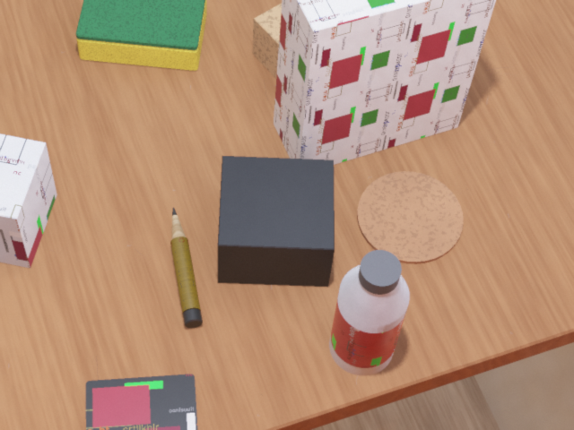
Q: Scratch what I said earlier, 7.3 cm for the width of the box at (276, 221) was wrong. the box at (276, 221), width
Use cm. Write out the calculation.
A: Depth ~ 93.4 cm
Edges: (219, 219), (334, 223)
Size in the image = sqrt((334 - 219)**2 + (223 - 219)**2) = 115 px
Focal length ~ 1160 px
Physical size = depth * size in the image / focal length = 93.4 * 115 / 1160 = 9.3 cm
